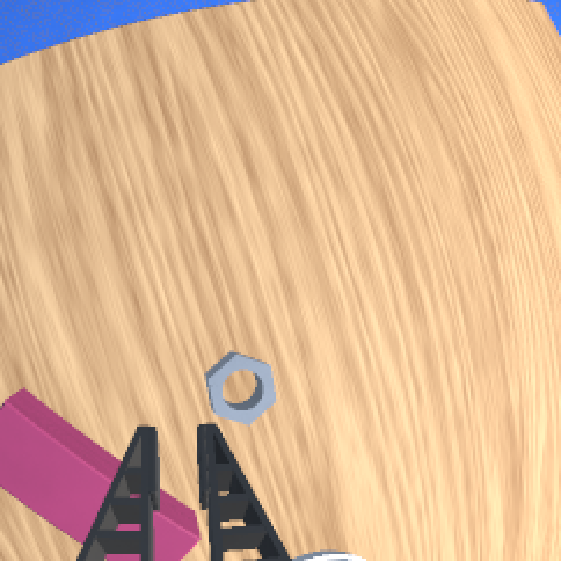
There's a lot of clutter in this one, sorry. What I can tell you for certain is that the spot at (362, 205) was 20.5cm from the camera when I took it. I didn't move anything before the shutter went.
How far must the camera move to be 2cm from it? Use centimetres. 18.5cm
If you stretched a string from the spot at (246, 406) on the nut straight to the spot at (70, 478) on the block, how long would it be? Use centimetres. 7.5cm
